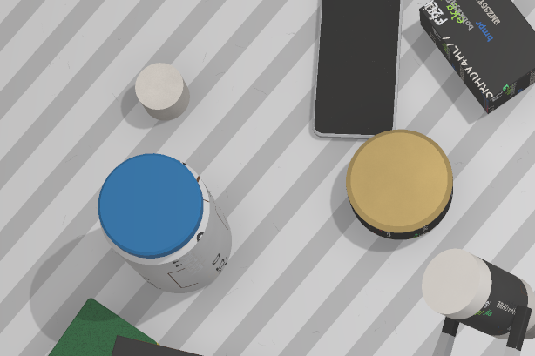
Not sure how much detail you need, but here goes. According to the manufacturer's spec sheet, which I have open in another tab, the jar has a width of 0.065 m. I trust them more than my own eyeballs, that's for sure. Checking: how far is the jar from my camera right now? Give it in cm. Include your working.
Real size = 6.5 cm (your figure)
Edge pixels: (126, 261), (204, 184)
Size in the image = √((204 - 126)² + (261 - 184)²) = 110 px
Focal length ≈ 1590 px
Depth = focal length × real size / size in the image = 1590 × 6.5 / 110 = 94.0 cm
